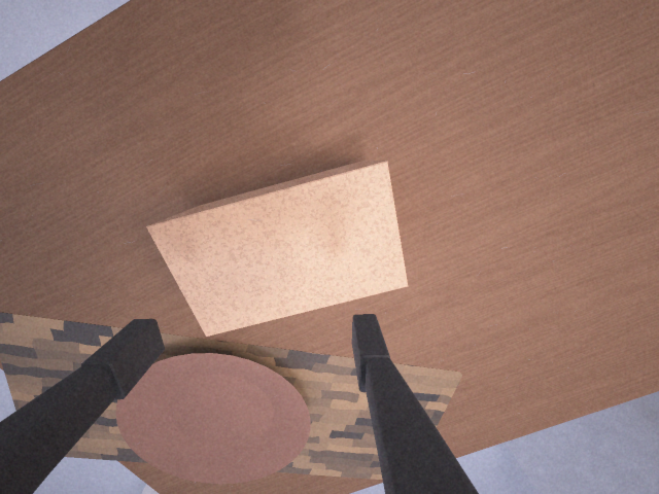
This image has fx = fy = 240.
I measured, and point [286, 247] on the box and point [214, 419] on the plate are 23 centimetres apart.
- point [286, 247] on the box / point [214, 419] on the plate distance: 23 centimetres
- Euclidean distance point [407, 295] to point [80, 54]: 27.3 centimetres
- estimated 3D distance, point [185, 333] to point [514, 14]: 32.8 centimetres
